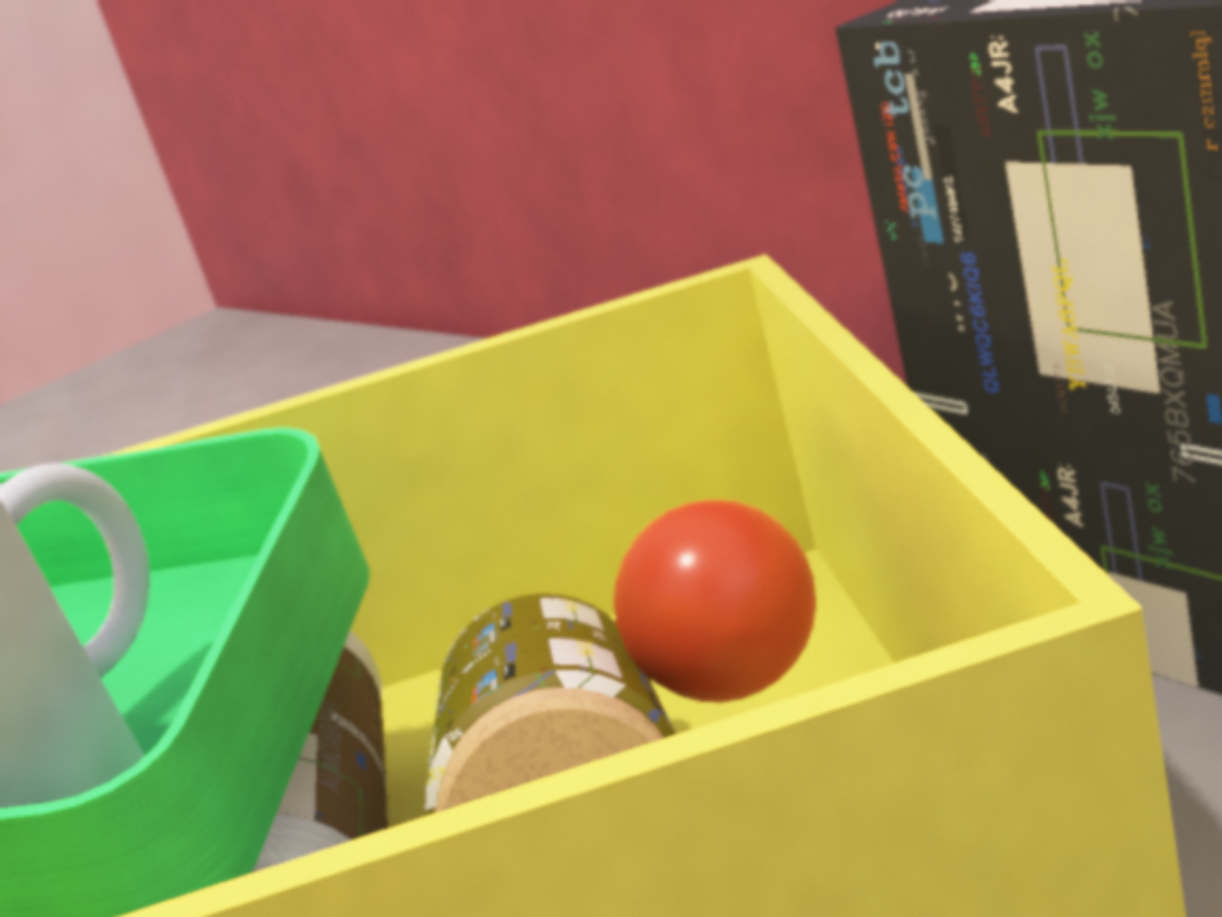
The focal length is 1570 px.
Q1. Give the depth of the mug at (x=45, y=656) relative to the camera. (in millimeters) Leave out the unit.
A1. 382

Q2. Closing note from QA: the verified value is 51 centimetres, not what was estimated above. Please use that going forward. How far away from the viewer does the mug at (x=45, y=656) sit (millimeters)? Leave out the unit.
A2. 510

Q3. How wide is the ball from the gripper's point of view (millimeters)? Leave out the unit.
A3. 73

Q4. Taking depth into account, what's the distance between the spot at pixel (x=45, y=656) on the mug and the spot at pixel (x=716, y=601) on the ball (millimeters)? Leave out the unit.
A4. 222

